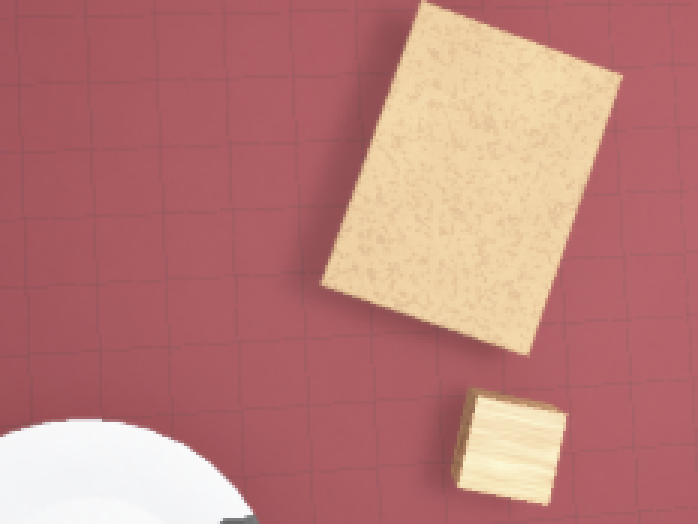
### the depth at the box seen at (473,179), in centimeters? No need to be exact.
41 centimeters

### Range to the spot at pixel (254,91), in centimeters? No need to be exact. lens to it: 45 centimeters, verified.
45 centimeters

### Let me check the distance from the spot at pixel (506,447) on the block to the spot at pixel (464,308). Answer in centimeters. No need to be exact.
6 centimeters

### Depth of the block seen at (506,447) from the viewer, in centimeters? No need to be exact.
41 centimeters

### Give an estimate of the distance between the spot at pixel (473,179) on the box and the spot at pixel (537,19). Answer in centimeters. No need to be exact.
9 centimeters

